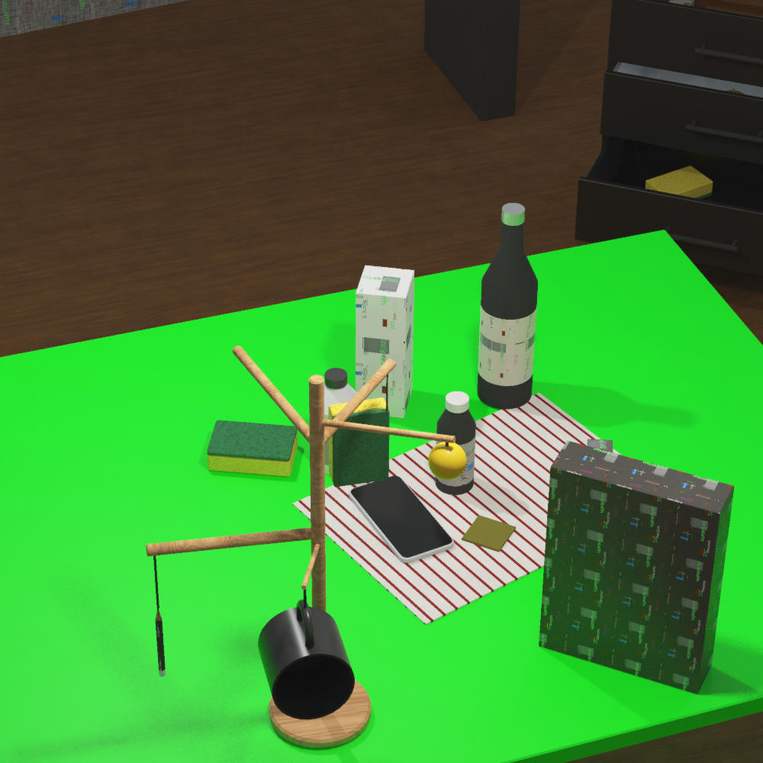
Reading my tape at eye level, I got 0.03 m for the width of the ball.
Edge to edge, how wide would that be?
0.03 m
